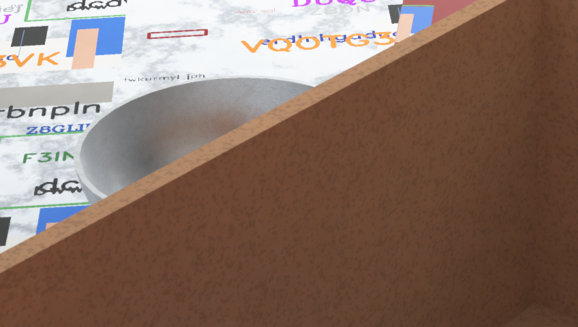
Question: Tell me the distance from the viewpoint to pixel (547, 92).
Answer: Approximately 780 millimeters

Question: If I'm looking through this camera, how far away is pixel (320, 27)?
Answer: Approximately 1131 millimeters

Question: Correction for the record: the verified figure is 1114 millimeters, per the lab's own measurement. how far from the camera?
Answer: 1114 millimeters

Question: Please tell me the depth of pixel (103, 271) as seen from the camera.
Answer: Approximately 599 millimeters

